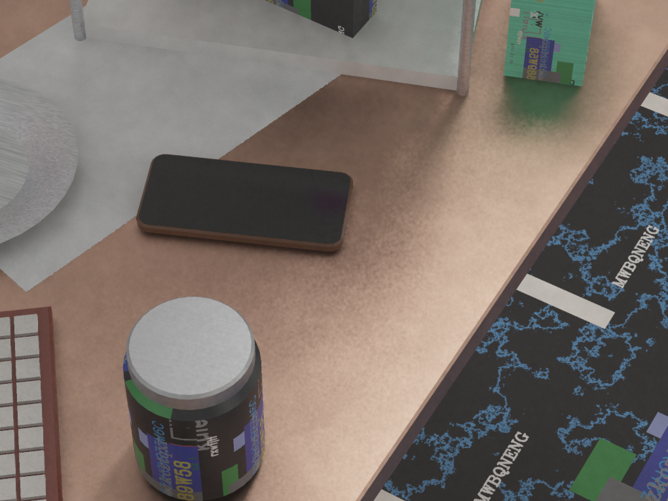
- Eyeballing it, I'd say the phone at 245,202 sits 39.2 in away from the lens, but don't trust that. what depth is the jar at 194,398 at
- 44.9 in
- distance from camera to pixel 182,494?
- 47.9 in
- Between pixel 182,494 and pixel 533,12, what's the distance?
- 18.3 in
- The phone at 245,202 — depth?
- 54.4 in
